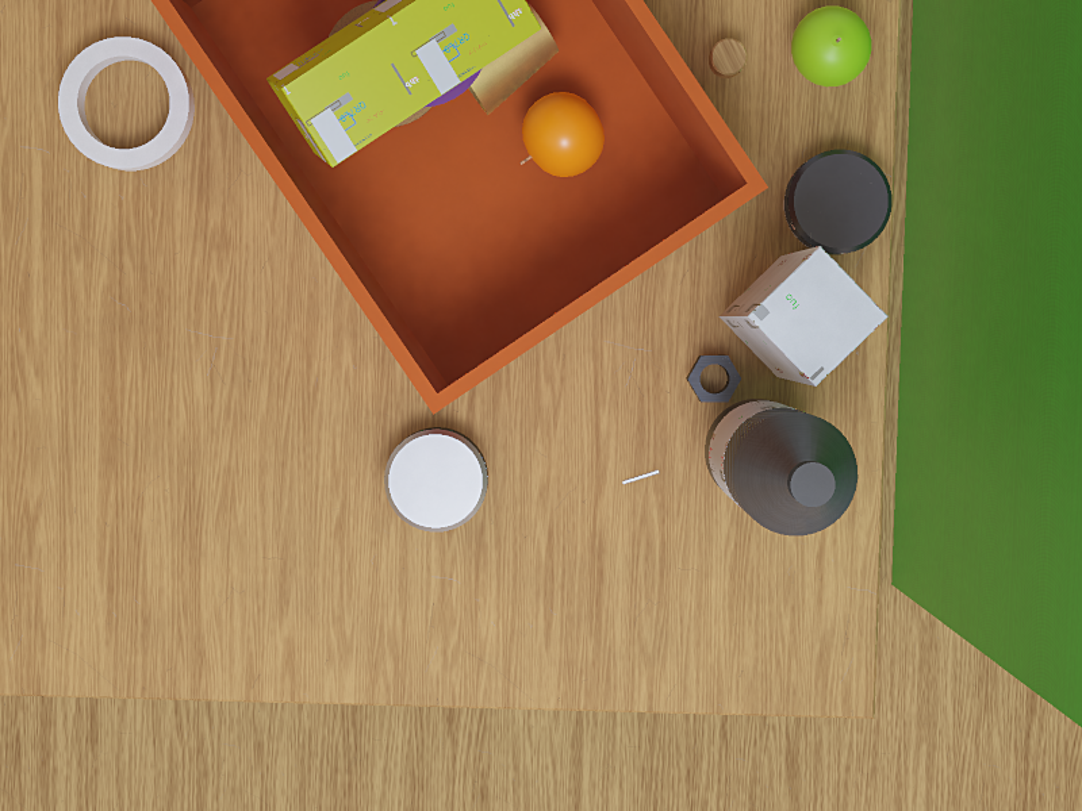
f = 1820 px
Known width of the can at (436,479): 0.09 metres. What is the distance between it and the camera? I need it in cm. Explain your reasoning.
True span: about 9.0 cm (given)
Edge pixels: (399, 516), (472, 443)
Span in the image = sqrt((472 - 399)^2 + (516 - 443)^2) = 103 px
Depth = focal length * true span / span in the image = 1820 * 9.0 / 103 = 159.0 cm
